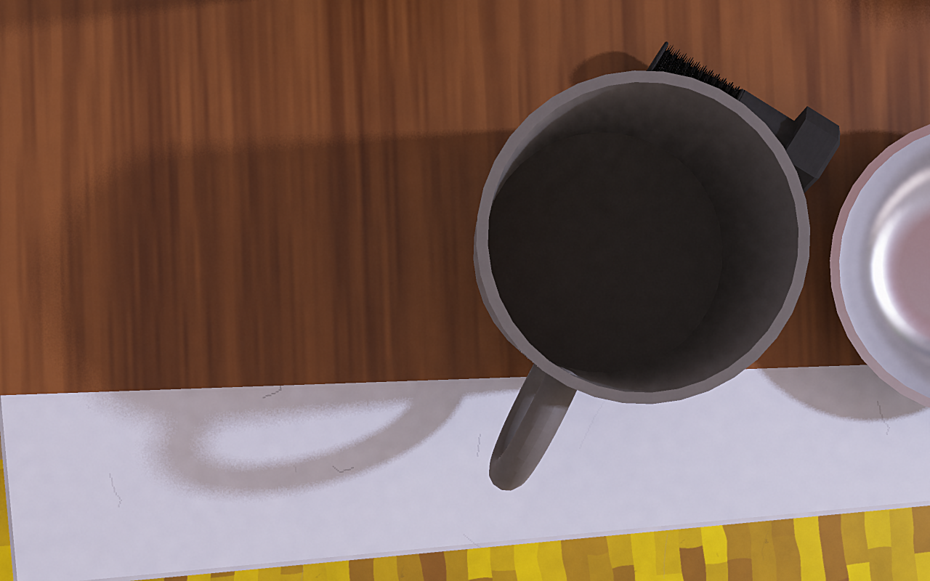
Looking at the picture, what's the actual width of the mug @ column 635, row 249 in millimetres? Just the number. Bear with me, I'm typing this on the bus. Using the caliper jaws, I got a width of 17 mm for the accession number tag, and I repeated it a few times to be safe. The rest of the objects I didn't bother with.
88
